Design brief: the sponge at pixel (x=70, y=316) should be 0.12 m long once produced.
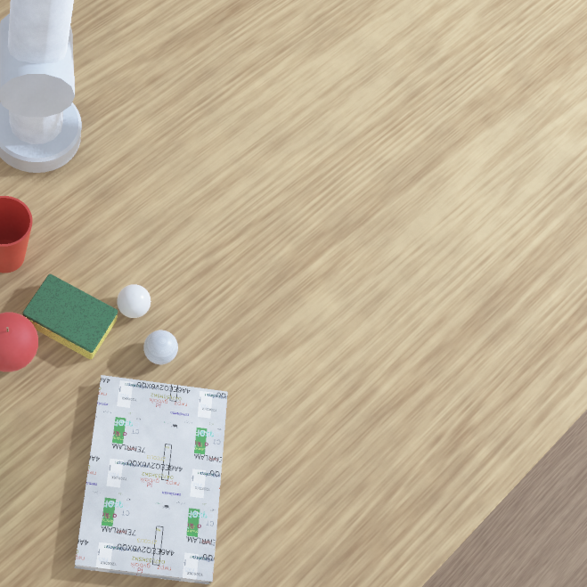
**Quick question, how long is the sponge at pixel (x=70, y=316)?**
About 0.1 m.

